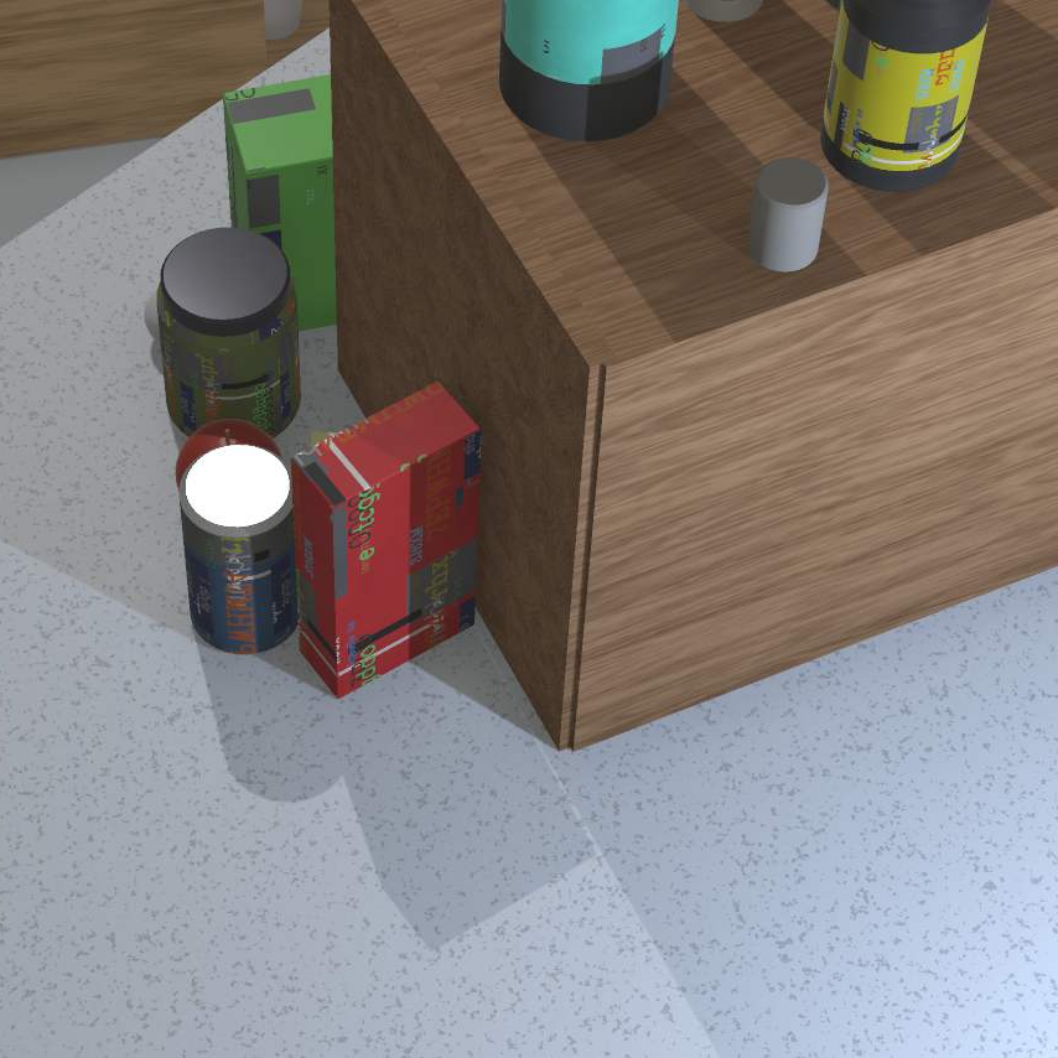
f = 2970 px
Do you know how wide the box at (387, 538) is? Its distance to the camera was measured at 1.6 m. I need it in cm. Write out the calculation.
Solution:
Depth ~ 160.0 cm (as stated)
Edge pixels: (295, 544), (477, 536)
Apparent size = sqrt((477 - 295)**2 + (544 - 536)**2) = 182 px
Real size = depth * apparent size / focal length = 160.0 * 182 / 2970 = 9.8 cm
